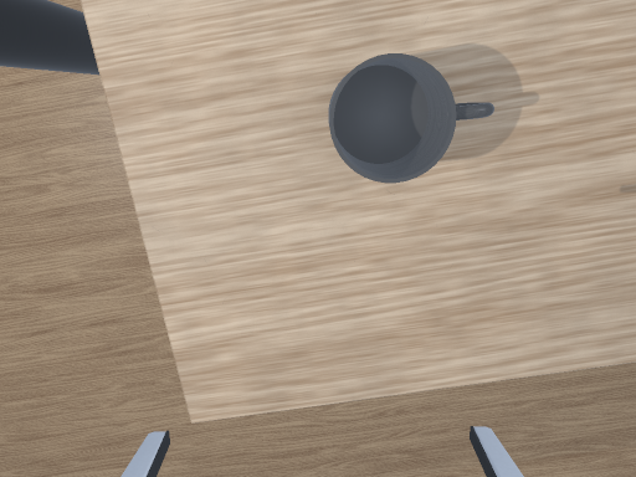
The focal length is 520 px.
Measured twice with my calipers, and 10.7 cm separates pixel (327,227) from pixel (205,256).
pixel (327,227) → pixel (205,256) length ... 10.7 cm.
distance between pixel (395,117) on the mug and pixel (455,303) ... 16.9 cm.
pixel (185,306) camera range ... 45.6 cm.
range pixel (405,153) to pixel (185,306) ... 22.9 cm.
